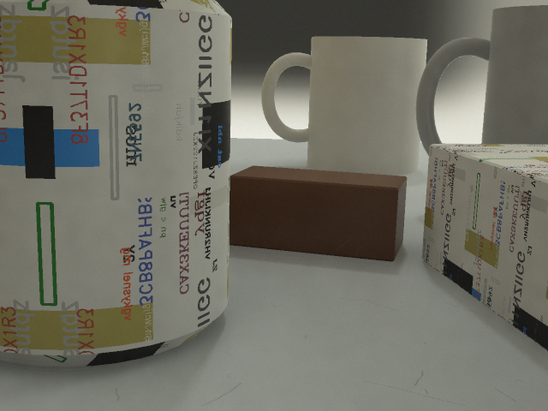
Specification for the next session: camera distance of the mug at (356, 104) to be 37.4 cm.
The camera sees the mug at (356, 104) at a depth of 51 cm.
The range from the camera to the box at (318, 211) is 30.5 cm.
